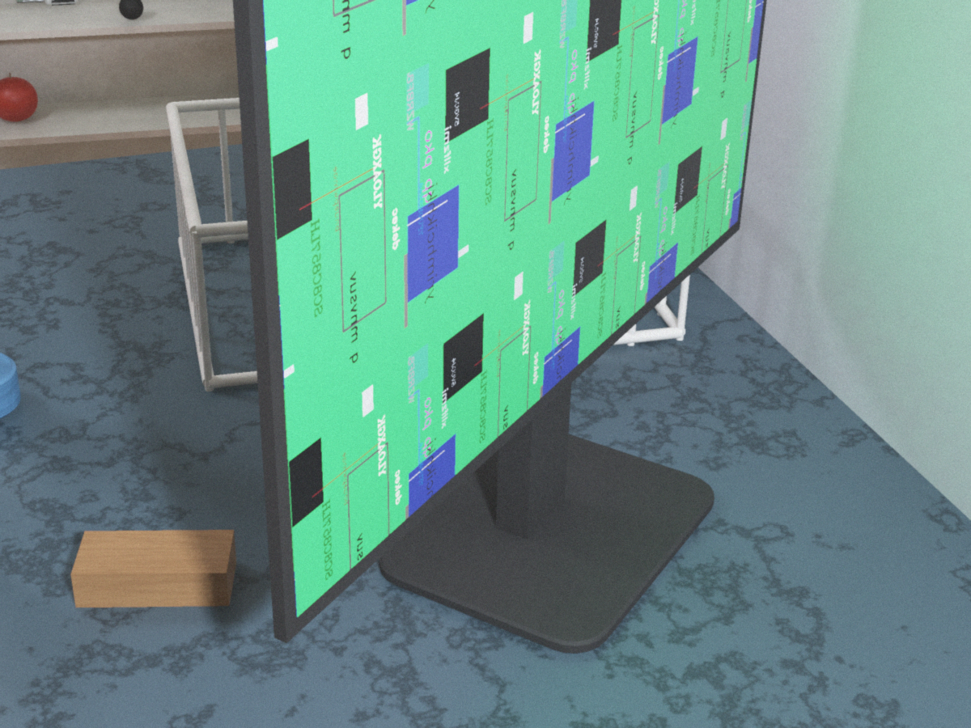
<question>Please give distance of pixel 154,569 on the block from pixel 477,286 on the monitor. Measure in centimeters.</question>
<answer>30.2 centimetres</answer>
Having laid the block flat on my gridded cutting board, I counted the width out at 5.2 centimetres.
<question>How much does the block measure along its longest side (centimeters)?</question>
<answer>10.4 centimetres</answer>
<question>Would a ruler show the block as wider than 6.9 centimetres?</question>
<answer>nope</answer>
